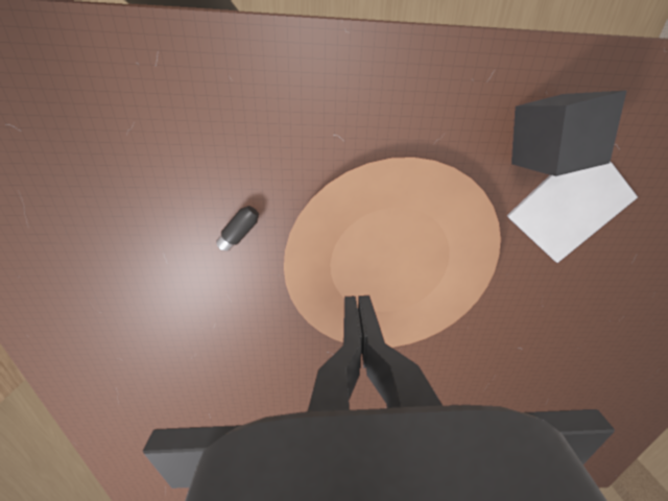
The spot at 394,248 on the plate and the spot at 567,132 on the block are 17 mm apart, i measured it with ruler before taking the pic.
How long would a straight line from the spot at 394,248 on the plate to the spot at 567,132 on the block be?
Roughly 16.7 cm. The 17 mm figure must have the wrong number or unit.
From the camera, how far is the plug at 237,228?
25.8 cm.
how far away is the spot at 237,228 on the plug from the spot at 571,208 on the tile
34.4 cm.
